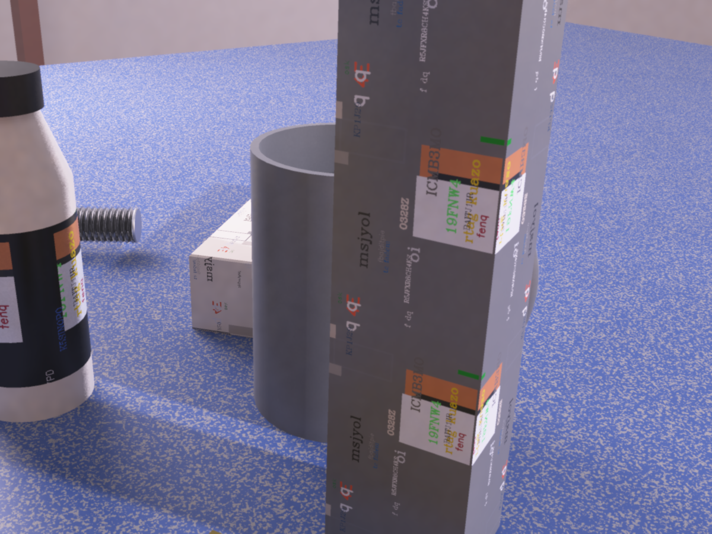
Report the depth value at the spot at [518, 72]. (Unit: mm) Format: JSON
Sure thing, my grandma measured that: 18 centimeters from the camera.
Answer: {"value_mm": 180}
